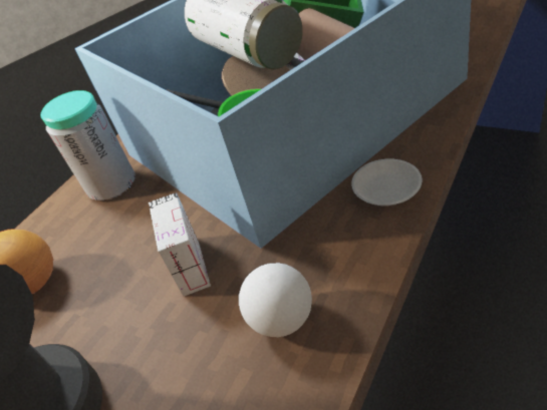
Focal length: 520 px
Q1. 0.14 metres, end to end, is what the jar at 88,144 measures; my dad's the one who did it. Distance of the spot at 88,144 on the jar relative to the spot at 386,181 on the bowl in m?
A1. 0.359 metres.

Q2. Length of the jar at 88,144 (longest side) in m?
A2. 0.14 metres.

